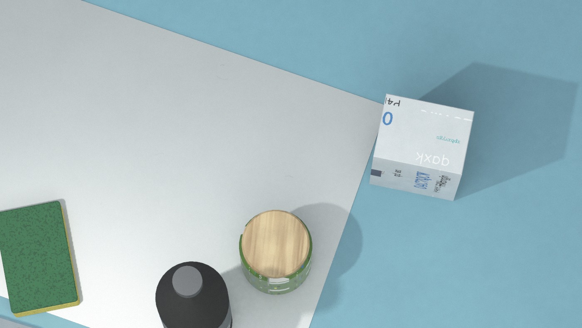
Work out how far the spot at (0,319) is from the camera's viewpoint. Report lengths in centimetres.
~358 cm
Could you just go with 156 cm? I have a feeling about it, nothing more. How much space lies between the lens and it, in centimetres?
~358 cm
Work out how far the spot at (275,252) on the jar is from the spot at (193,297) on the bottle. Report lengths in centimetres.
~19 cm
